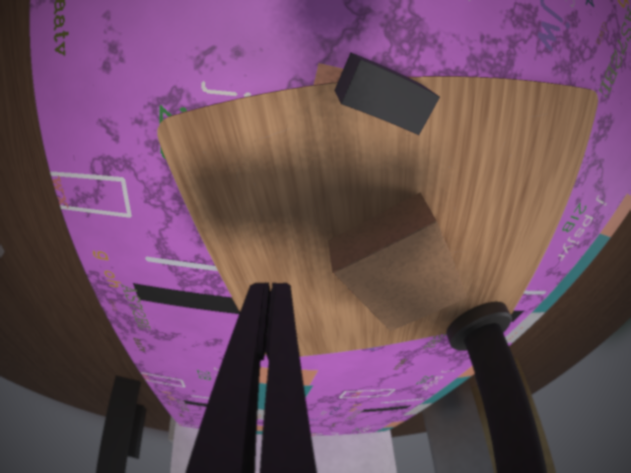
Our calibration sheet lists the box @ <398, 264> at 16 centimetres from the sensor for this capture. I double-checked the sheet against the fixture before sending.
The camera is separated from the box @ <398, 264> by 16 centimetres.
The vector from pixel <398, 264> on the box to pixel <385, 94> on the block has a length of 9.1 centimetres.
